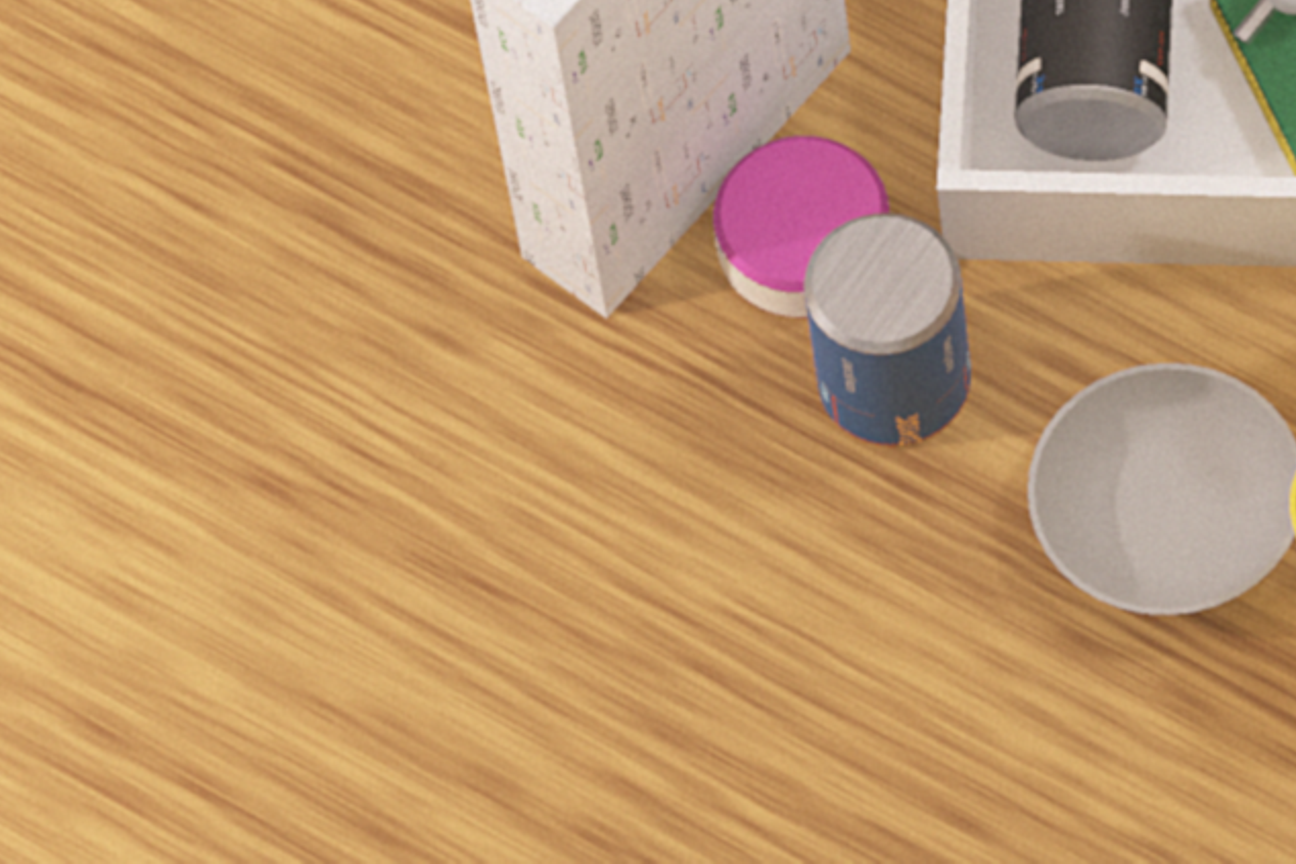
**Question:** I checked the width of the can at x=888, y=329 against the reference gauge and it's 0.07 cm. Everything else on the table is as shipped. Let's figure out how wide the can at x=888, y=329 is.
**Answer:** I think there's been a mix-up: it looks like 0.07 meters, not 0.07 cm.

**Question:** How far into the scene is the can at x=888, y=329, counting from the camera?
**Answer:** 4.5 meters

